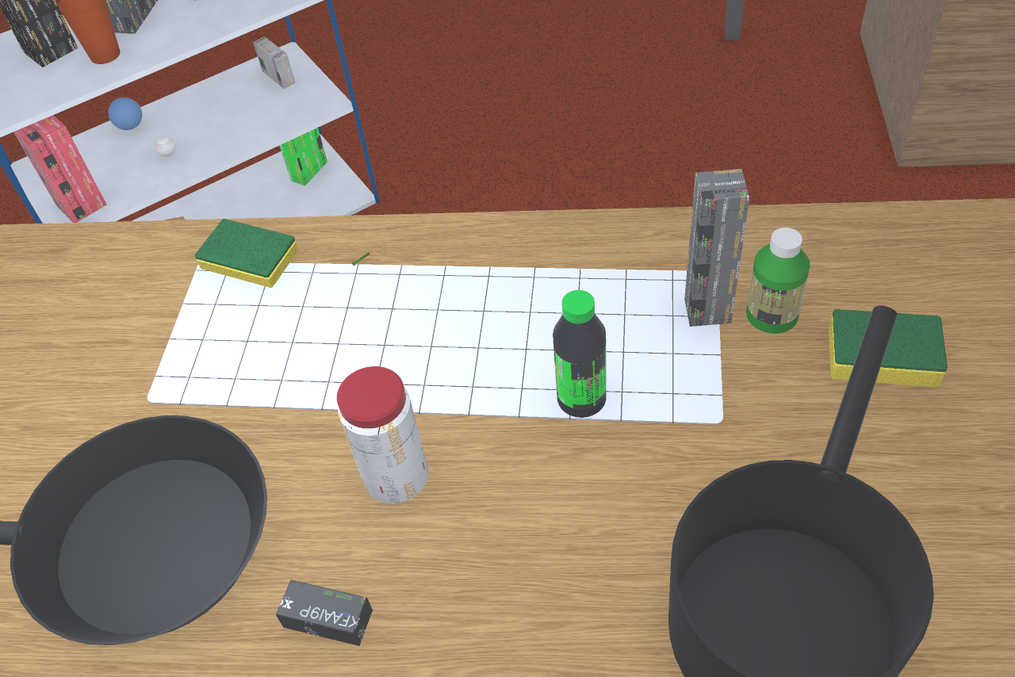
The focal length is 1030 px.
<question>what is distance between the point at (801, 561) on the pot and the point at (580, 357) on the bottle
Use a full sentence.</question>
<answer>The direct distance between the point at (801, 561) on the pot and the point at (580, 357) on the bottle works out to 27 centimeters.</answer>
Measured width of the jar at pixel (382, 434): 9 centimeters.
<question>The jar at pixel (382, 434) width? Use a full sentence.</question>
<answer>For the jar at pixel (382, 434), the width is 9 centimeters.</answer>
